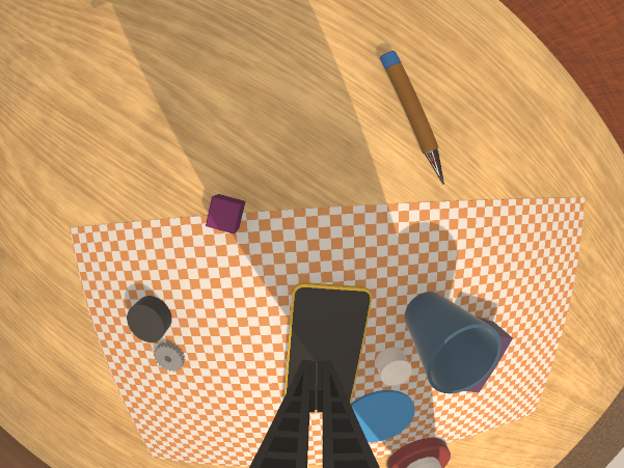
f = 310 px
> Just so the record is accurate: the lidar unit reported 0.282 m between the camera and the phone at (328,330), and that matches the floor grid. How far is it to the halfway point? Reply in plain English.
That comes to 0.141 m.
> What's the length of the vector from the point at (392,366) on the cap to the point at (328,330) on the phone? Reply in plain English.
I get 0.074 m.
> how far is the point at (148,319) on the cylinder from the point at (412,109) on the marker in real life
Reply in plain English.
I get 0.3 m.
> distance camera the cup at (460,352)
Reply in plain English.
0.248 m.
